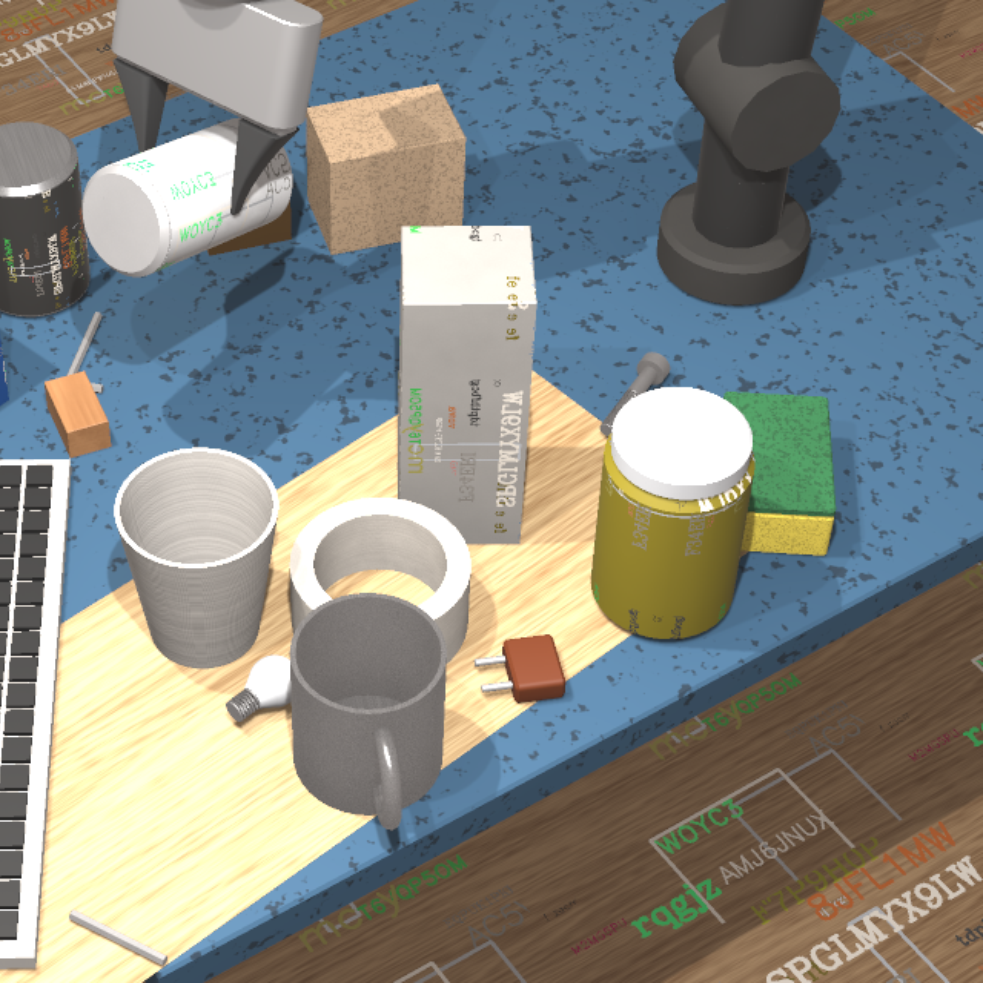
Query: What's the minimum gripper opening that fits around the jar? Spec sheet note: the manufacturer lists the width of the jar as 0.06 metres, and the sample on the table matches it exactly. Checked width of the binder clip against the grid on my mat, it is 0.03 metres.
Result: 0.06 metres
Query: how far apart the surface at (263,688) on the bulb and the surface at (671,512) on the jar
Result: about 0.18 metres
